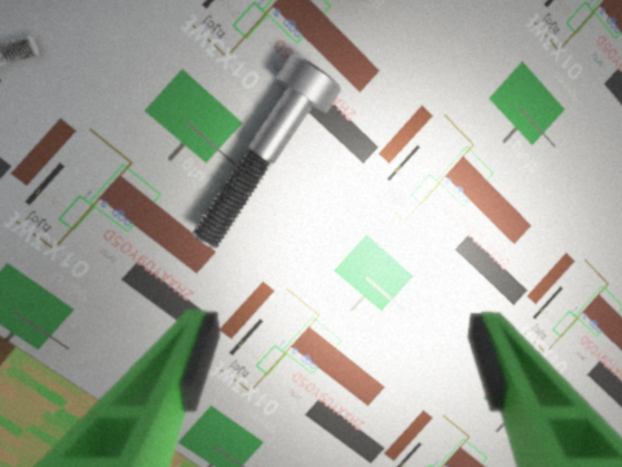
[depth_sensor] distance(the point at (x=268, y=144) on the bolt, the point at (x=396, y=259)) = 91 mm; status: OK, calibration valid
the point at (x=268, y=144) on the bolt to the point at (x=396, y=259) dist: 91 mm
